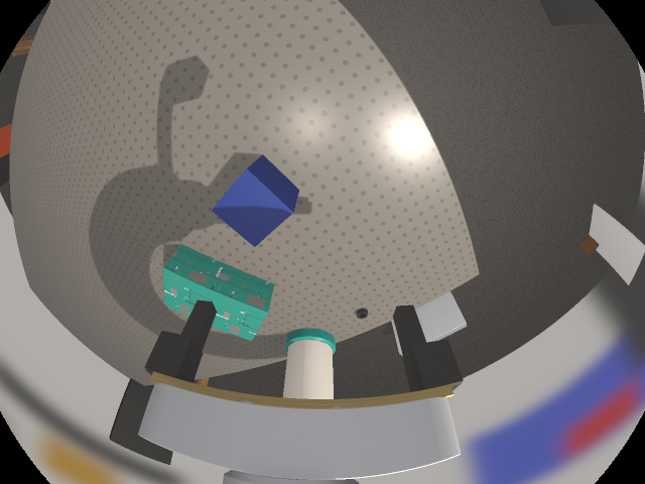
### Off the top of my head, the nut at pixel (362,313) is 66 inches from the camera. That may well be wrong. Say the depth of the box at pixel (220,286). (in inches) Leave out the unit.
9.9

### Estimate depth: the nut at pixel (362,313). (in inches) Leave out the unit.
12.7

